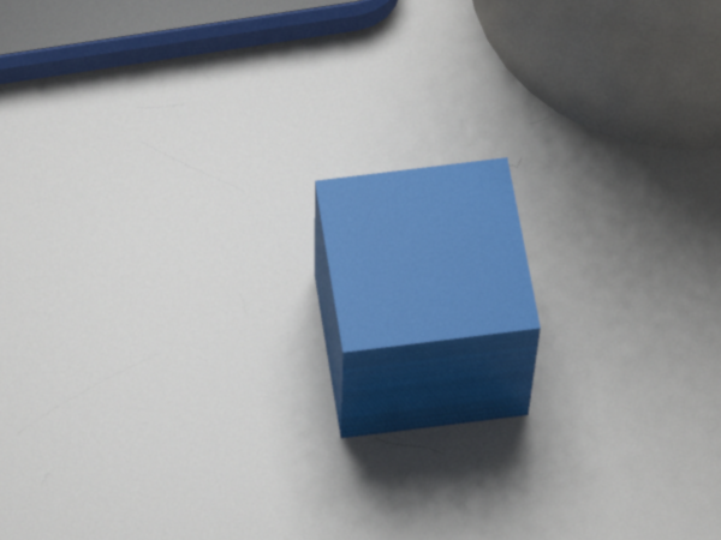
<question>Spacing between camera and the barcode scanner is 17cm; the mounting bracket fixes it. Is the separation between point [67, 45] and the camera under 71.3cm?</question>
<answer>Yes.</answer>
